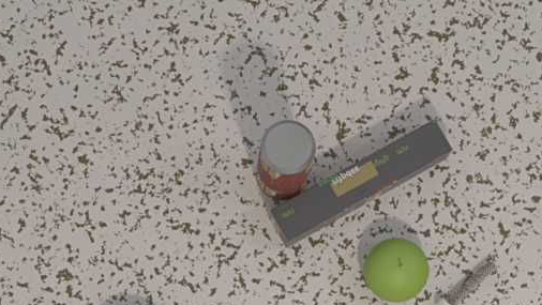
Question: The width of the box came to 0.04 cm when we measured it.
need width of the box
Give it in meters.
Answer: It looks closer to 0.04 m, so I'd double-check that 0.04 cm.

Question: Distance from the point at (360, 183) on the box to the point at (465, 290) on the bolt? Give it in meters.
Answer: Approx. 0.15 m.

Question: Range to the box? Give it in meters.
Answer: Approx. 1.59 m.

